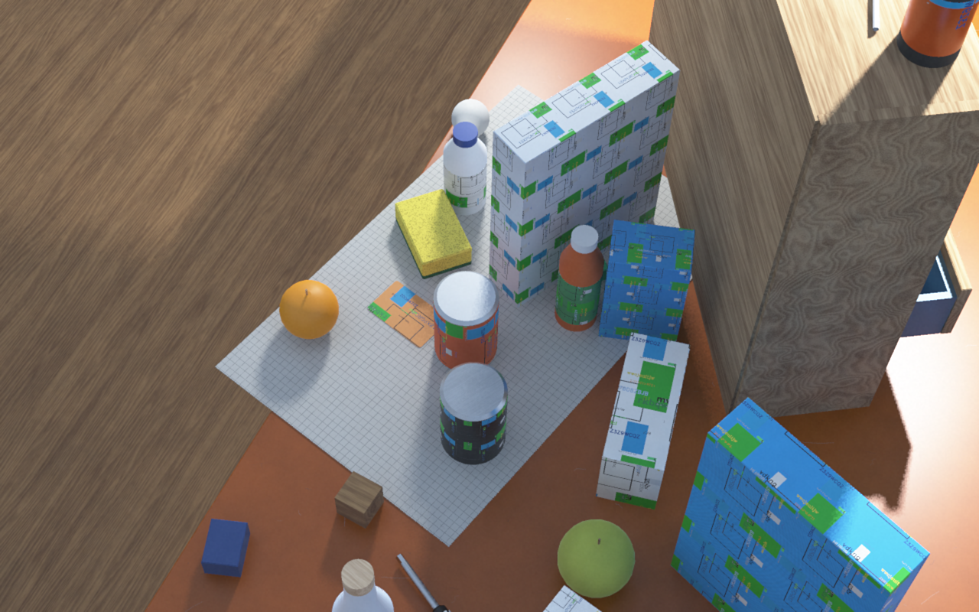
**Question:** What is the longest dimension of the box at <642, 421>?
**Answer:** 0.18 m

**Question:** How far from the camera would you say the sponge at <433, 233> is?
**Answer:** 1.89 m

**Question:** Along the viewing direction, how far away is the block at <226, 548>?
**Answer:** 1.66 m

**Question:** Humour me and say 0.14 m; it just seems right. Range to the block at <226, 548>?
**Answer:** 1.66 m

